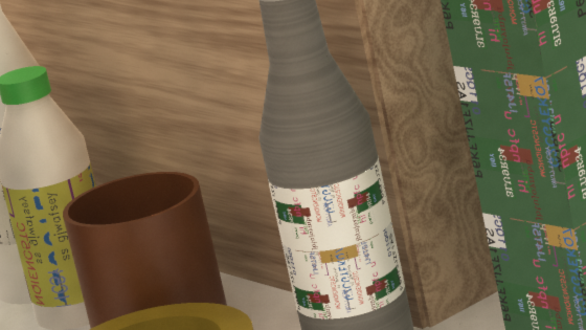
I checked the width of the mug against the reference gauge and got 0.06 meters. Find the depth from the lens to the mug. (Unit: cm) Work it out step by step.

Physical size ≈ 6.0 cm (from the question)
Edges: (75, 264), (209, 233)
Size in the image = √((209 − 75)² + (264 − 233)²) = 138 px
Focal length ≈ 2660 px
Distance = focal length × physical size / size in the image = 2660 × 6.0 / 138 = 115.7 cm
